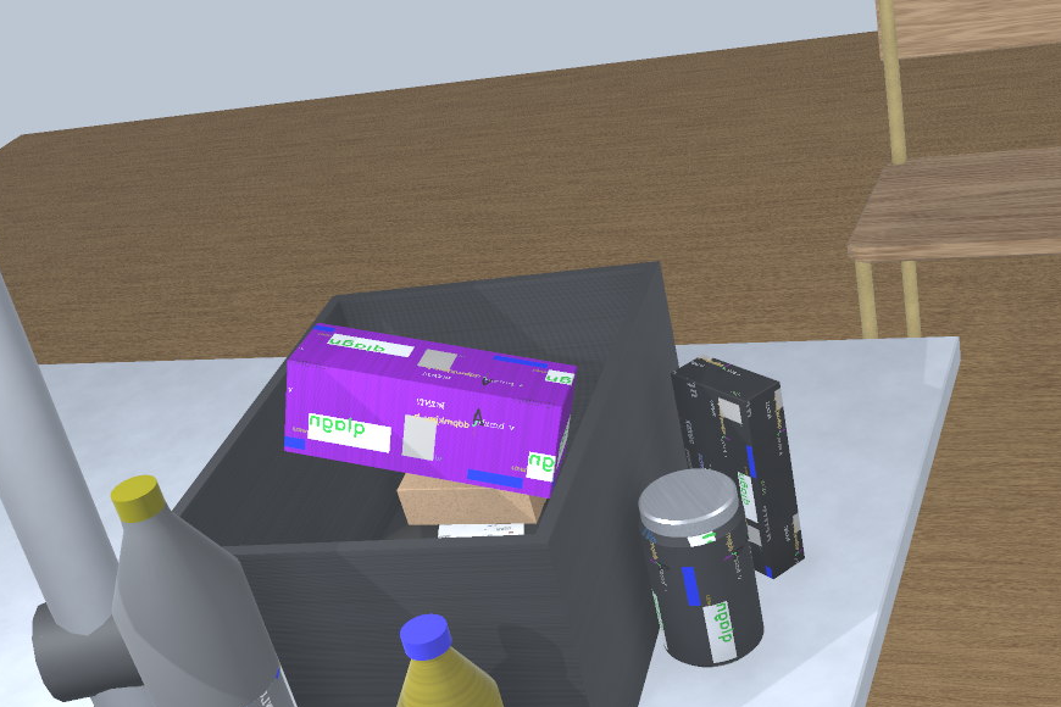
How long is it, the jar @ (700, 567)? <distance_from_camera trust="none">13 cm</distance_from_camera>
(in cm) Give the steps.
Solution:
Distance from the camera ~ 110.8 cm
Edges: (682, 471), (721, 665)
Size in pixels = sqrt((721 - 682)**2 + (665 - 471)**2) = 198 px
Focal length ~ 1490 px
Physical size = distance from the camera * size in pixels / focal length = 110.8 * 198 / 1490 = 14.7 cm
